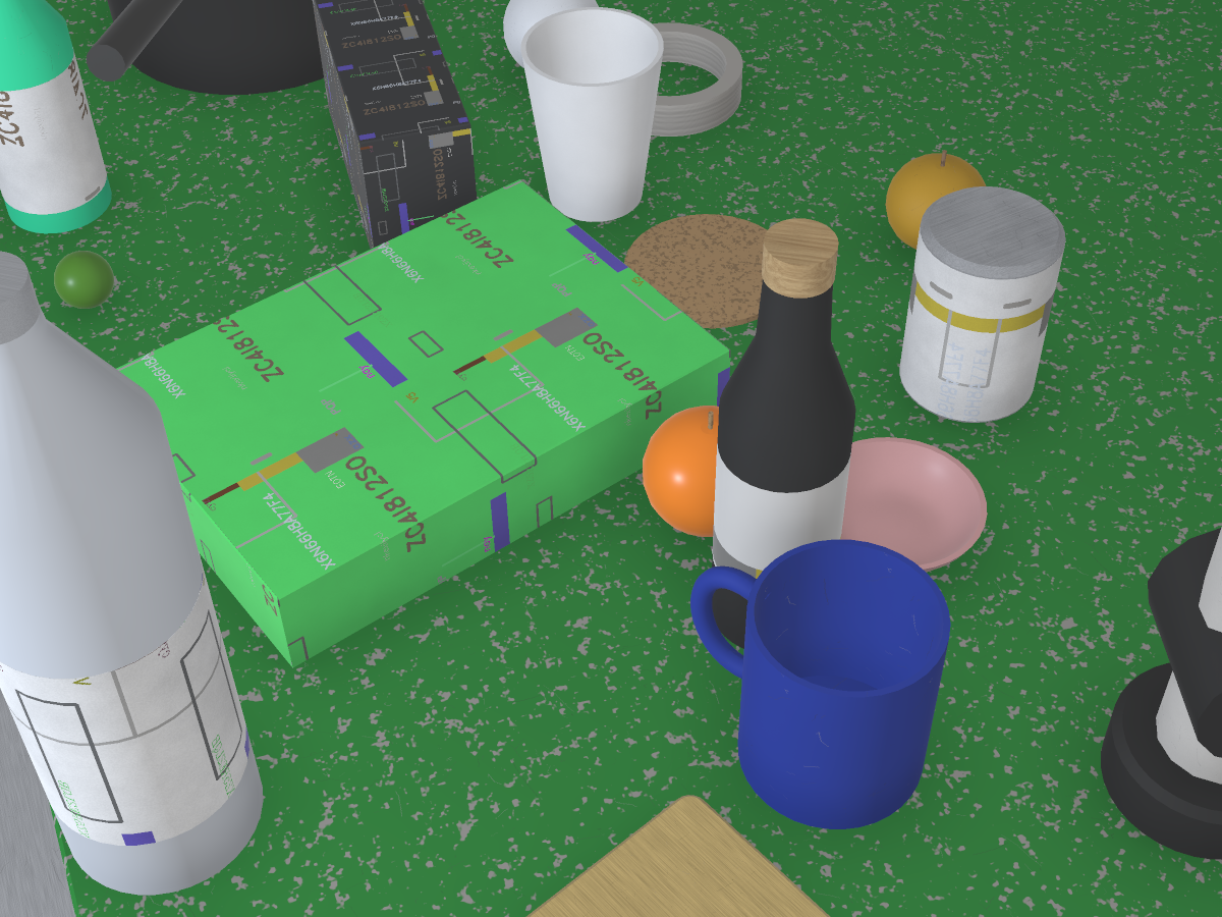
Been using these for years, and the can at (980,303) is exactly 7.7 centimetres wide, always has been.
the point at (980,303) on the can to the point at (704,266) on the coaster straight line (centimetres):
22.2
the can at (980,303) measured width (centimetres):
7.7
